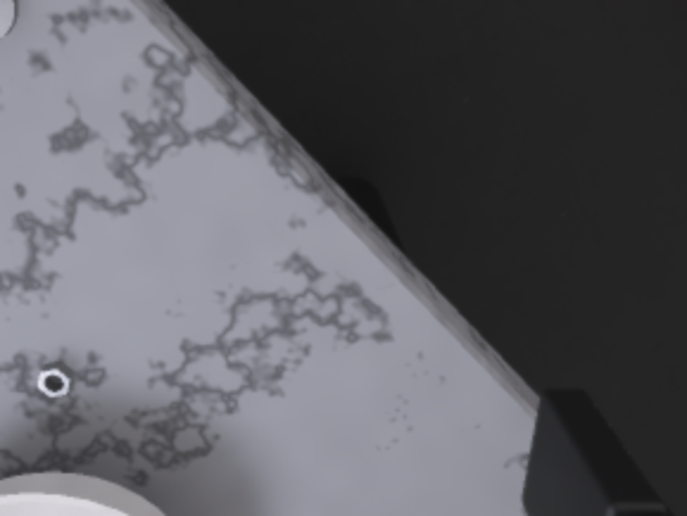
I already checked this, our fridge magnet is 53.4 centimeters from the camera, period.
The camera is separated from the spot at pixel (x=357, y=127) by 91.7 centimeters.
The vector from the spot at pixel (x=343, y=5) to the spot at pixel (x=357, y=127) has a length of 15.9 centimeters.
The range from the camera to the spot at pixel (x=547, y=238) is 101.4 centimeters.
